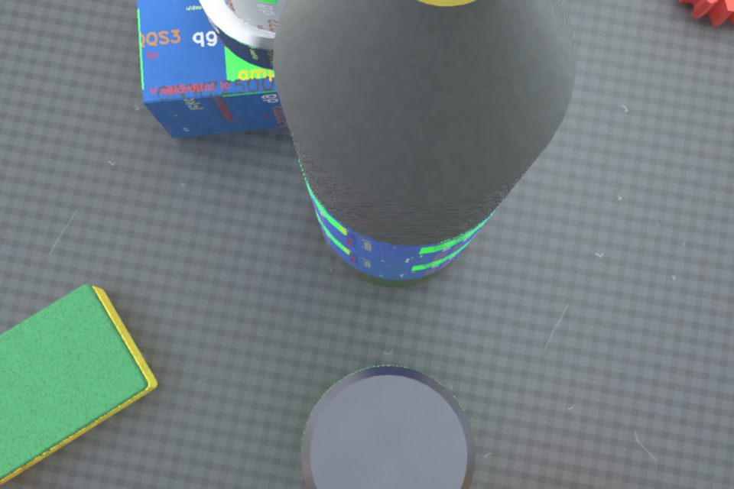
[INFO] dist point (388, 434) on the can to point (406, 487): 2.3 centimeters
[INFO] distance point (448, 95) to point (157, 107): 25.9 centimeters
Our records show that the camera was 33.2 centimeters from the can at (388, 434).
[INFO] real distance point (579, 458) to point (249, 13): 29.2 centimeters
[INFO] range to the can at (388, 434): 33.2 centimeters
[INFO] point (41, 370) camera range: 42 centimeters
